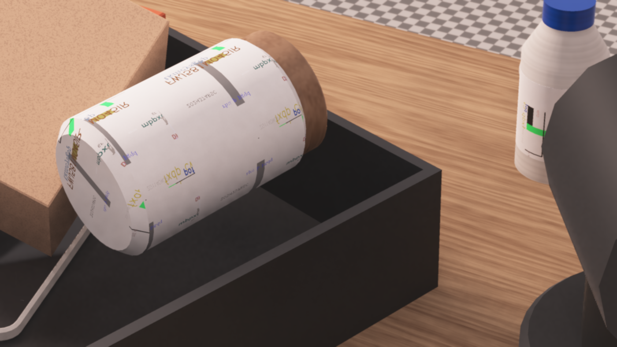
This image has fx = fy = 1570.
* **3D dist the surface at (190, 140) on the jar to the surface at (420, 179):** 12cm
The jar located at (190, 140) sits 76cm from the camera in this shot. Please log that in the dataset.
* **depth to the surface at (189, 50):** 93cm
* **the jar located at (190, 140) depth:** 76cm
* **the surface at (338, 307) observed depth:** 79cm
